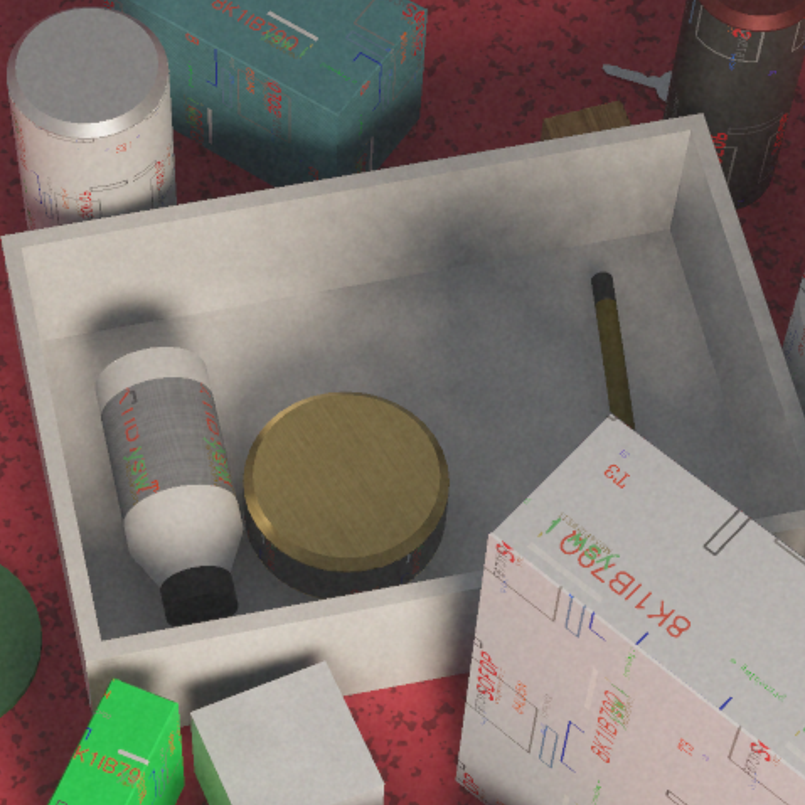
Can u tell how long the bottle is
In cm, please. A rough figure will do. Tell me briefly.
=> Roughly 12 cm.
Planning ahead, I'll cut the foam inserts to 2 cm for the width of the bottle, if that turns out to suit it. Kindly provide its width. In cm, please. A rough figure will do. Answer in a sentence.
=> That'd be about 5 cm.
